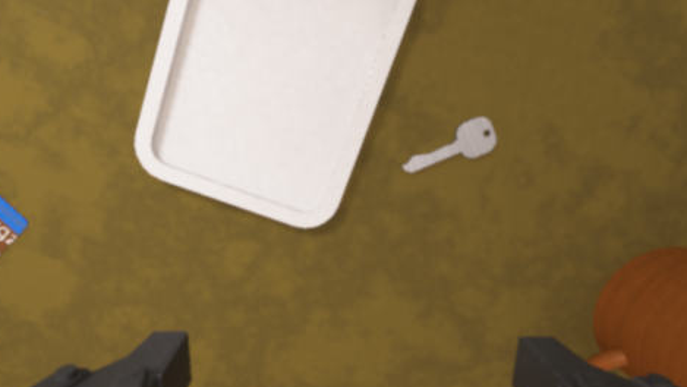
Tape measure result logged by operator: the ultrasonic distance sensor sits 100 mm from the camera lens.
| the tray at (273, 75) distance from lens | 207 mm. |
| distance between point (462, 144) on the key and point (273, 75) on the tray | 108 mm. |
